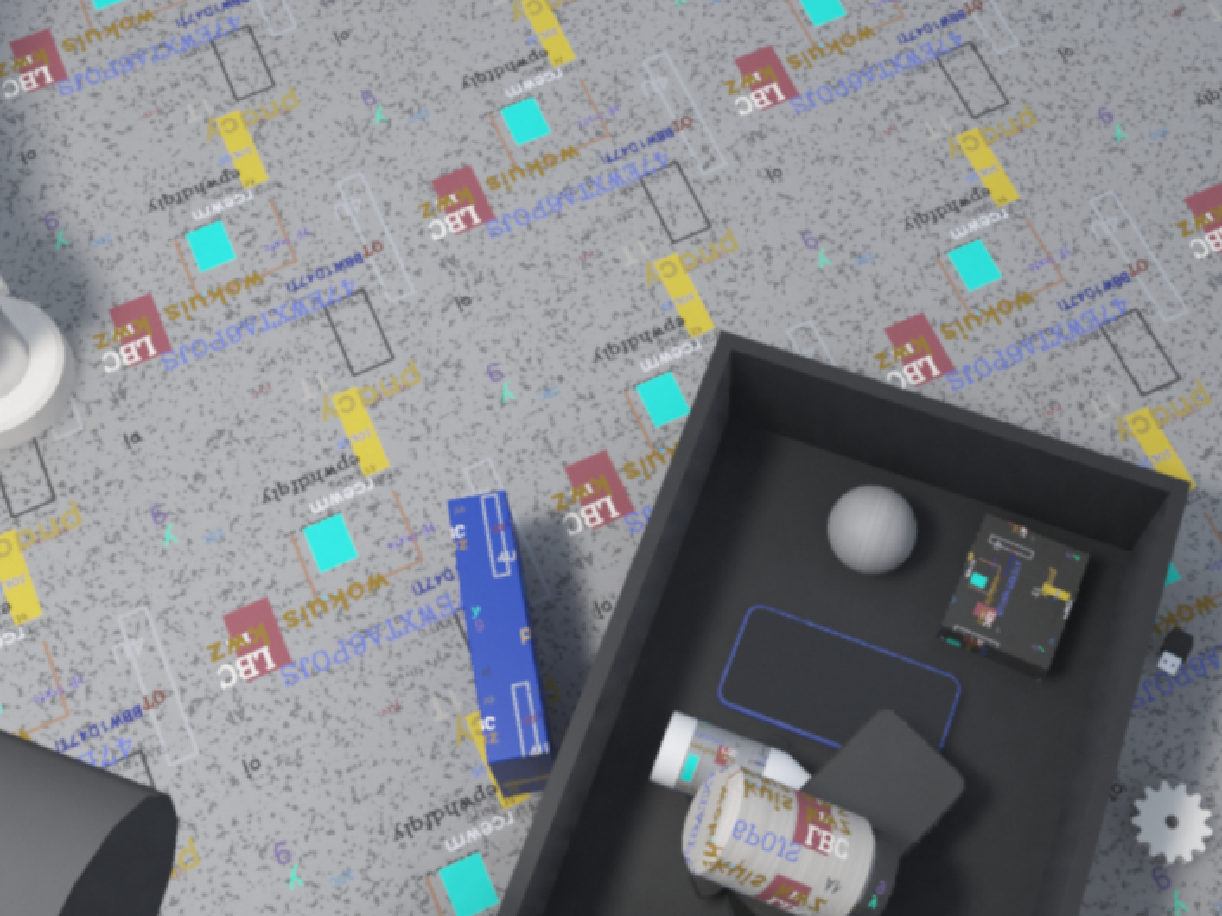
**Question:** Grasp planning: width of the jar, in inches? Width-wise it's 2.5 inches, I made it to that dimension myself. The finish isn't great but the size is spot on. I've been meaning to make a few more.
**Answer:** 2.5 inches

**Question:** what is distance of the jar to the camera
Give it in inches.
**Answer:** 43.2 inches

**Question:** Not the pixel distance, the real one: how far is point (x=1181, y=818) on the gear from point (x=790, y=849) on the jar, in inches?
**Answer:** 11.4 inches

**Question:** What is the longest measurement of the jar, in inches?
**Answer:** 4.9 inches

